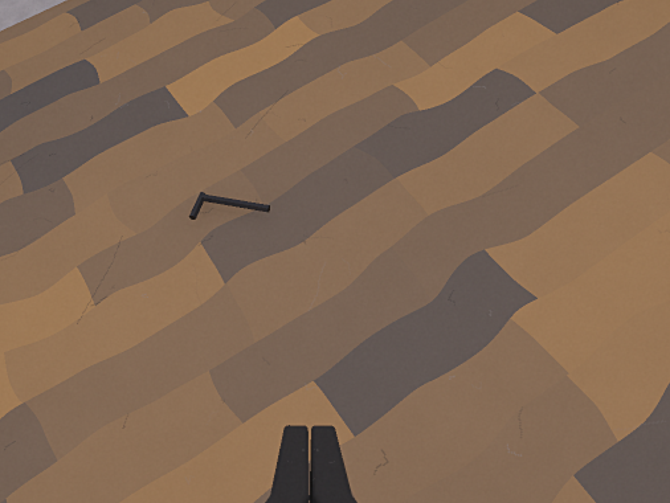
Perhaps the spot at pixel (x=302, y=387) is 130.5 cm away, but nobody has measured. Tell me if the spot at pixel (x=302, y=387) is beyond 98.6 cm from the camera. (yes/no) no
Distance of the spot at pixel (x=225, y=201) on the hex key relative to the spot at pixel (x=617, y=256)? A straight line from the spot at pixel (x=225, y=201) on the hex key to the spot at pixel (x=617, y=256) would be 16.9 cm long.
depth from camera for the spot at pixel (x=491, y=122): In camera coordinates, the spot at pixel (x=491, y=122) has a depth of 28.7 cm.
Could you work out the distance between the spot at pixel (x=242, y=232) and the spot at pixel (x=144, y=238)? A straight line from the spot at pixel (x=242, y=232) to the spot at pixel (x=144, y=238) would be 4.6 cm long.
